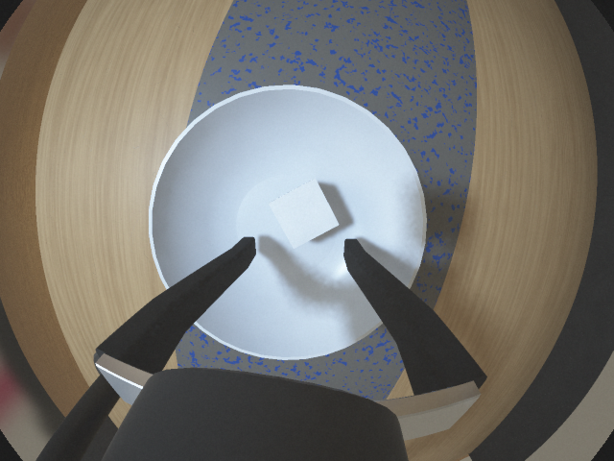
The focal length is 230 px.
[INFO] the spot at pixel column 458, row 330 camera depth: 0.215 metres
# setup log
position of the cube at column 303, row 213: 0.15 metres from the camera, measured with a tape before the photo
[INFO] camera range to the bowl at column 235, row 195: 0.178 metres
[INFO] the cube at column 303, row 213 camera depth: 0.15 metres
